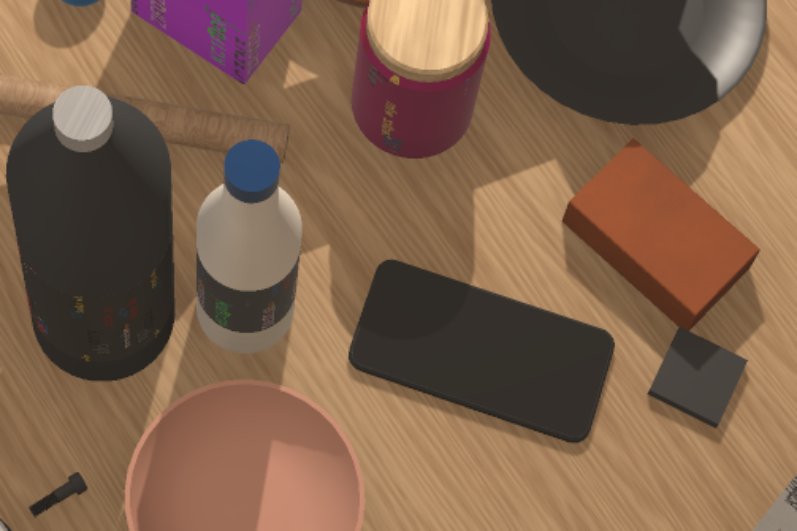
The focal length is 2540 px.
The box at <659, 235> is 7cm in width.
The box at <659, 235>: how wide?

7cm

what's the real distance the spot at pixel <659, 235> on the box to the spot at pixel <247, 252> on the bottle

about 30cm

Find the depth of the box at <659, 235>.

about 161cm

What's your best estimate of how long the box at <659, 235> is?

about 11cm

